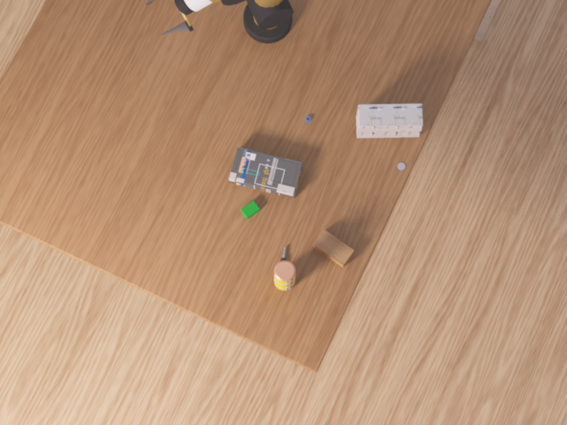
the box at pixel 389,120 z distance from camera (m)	3.44
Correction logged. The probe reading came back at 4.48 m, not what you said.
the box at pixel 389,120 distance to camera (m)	4.48
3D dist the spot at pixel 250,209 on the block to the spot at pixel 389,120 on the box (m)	0.55
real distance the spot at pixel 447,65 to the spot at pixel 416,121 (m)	0.31
